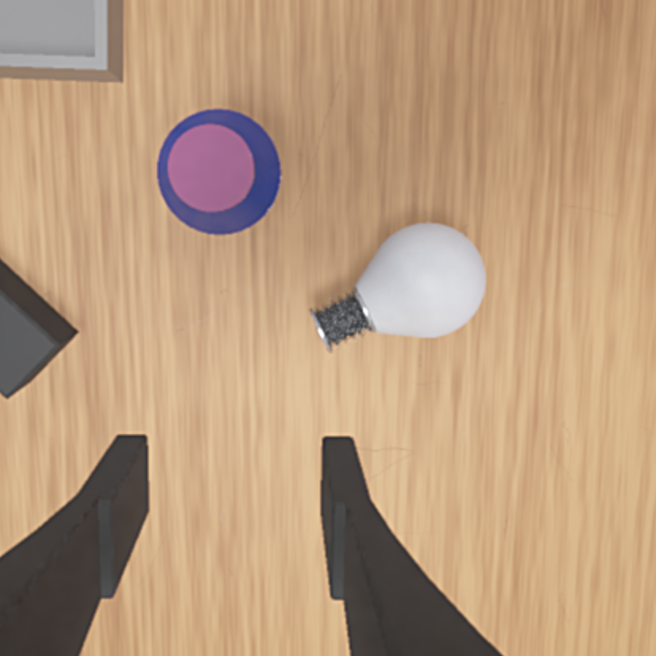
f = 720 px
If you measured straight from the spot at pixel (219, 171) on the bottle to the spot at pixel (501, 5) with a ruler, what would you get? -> 8 inches.
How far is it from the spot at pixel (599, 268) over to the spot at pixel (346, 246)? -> 5 inches.
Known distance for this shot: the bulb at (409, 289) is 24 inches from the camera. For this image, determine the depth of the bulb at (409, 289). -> 24 inches.
